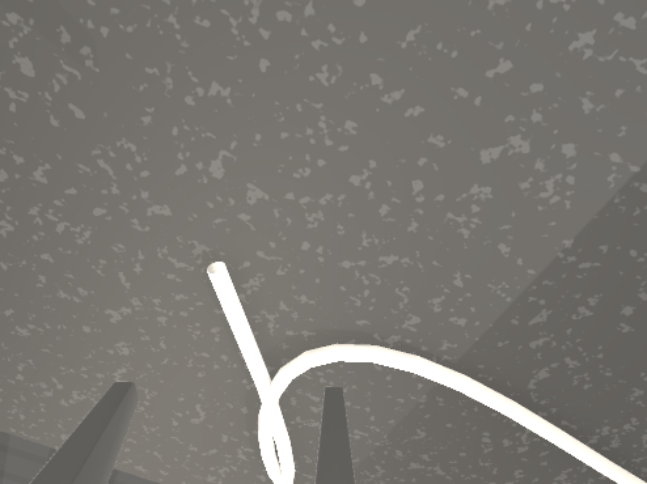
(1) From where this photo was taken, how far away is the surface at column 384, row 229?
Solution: 147 millimeters
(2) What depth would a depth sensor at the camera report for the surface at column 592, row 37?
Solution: 111 millimeters
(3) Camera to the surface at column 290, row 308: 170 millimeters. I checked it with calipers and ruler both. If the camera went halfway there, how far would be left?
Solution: 85 millimeters
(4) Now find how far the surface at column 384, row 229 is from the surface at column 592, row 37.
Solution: 67 millimeters
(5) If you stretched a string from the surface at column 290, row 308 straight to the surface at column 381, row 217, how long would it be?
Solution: 45 millimeters
